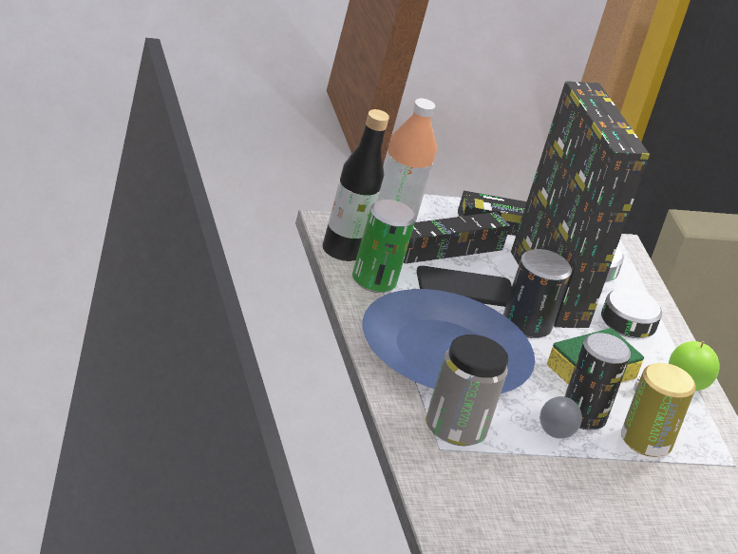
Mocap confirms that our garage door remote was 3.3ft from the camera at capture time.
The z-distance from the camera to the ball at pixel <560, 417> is 10.2ft.
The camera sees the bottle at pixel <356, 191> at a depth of 10.9ft.
